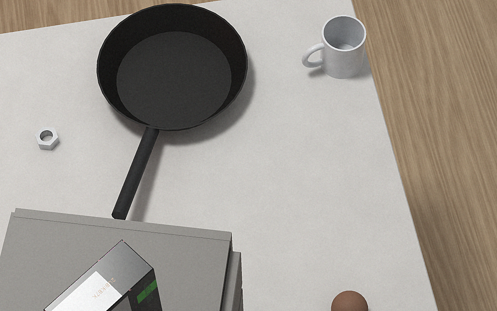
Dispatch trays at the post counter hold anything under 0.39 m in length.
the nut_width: 0.03 m
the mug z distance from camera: 1.89 m
